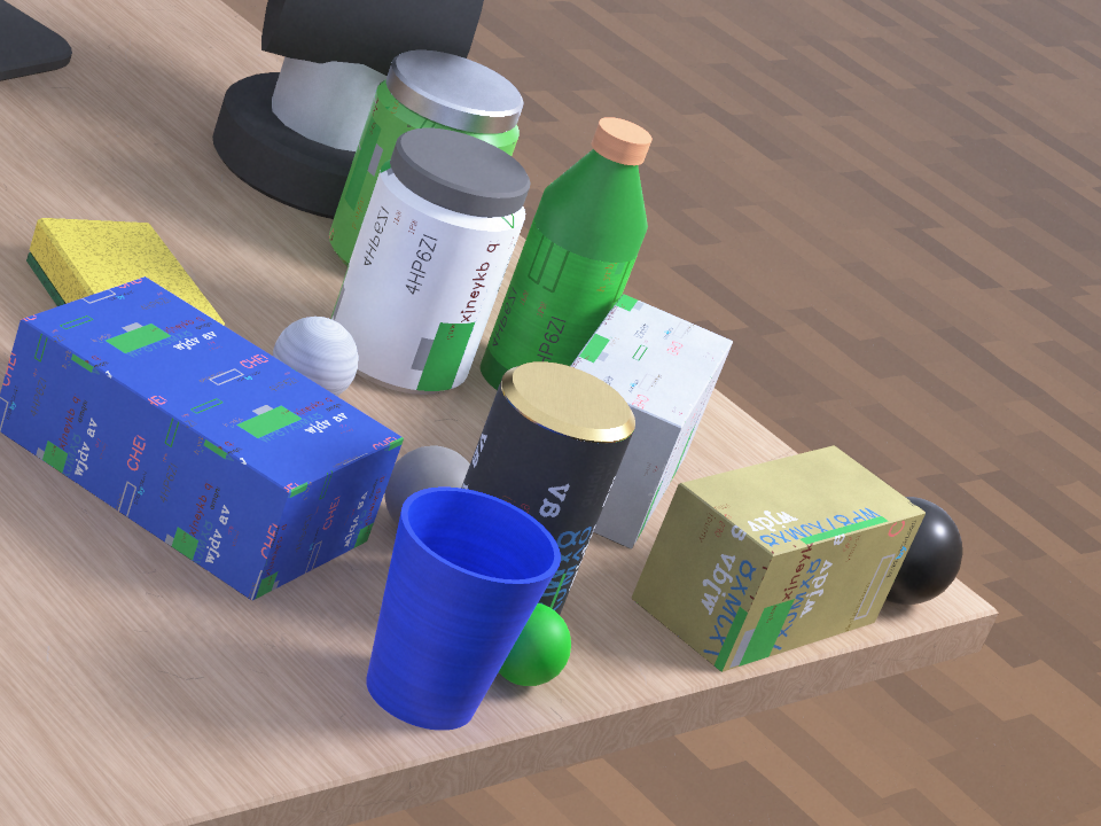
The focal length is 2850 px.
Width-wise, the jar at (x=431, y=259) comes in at 8 centimetres.
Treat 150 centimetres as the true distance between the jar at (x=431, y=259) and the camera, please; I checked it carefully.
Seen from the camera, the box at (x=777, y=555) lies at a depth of 136 centimetres.
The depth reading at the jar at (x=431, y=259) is 150 centimetres.
